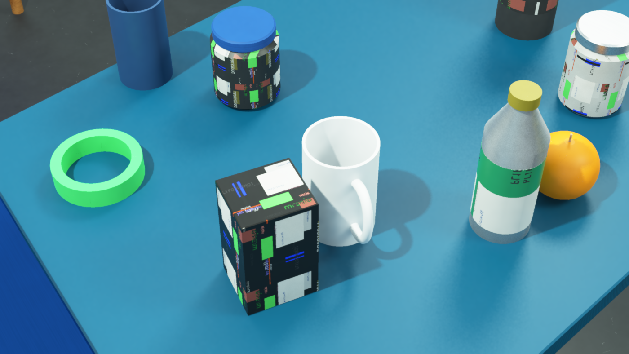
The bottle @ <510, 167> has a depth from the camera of 0.91 m.
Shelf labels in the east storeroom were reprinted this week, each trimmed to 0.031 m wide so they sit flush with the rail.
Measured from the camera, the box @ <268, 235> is 0.86 m away.
